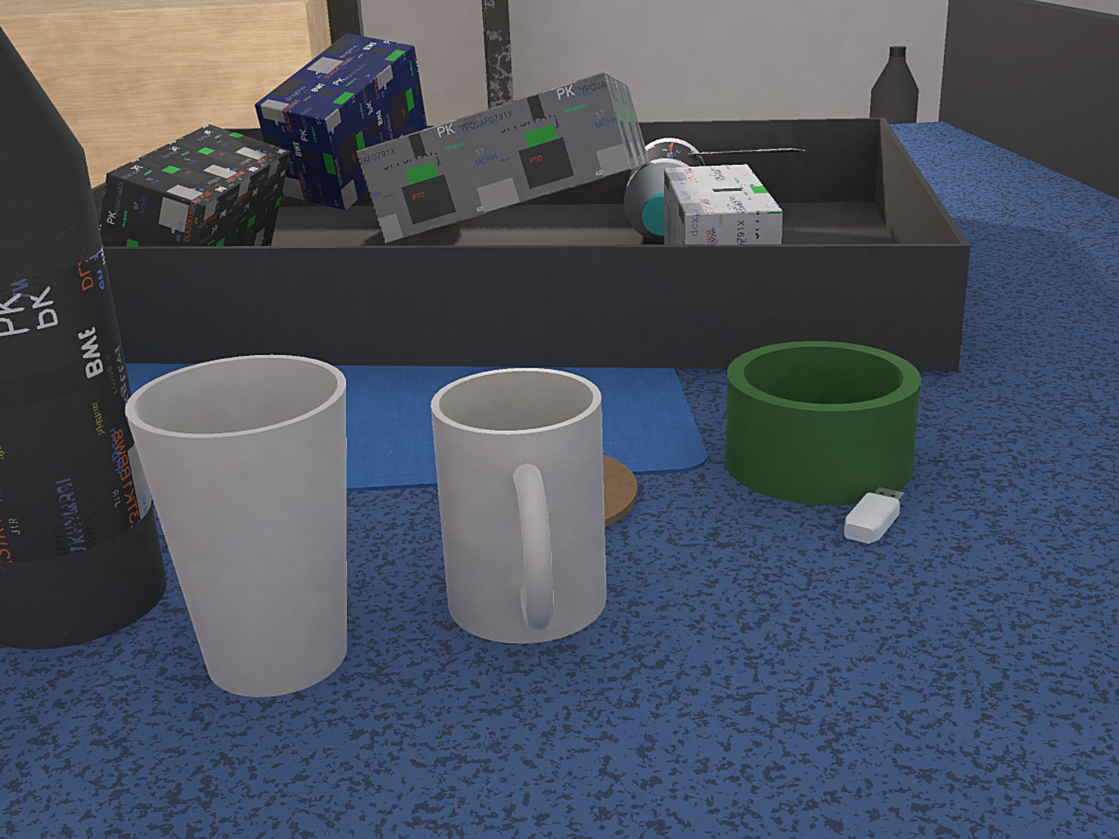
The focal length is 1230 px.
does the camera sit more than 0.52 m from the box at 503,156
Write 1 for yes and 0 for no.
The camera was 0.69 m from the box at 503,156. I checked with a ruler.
1

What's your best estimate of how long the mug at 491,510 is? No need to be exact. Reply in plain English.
0.1 m.

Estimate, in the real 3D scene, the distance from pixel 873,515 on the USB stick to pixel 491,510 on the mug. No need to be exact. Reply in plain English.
I get 0.17 m.

